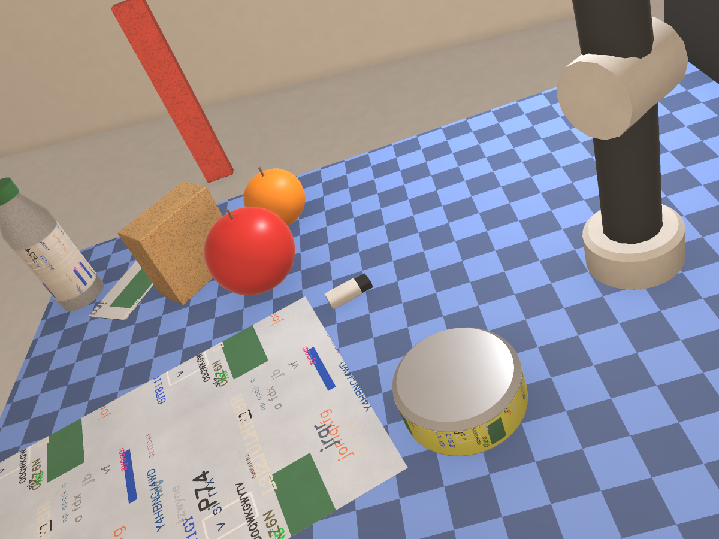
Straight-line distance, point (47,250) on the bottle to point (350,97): 2.46 meters.
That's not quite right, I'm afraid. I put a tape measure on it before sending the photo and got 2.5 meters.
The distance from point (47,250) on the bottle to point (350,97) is 2.5 meters.
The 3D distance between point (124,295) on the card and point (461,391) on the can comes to 0.42 meters.
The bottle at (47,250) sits 0.66 meters from the camera.
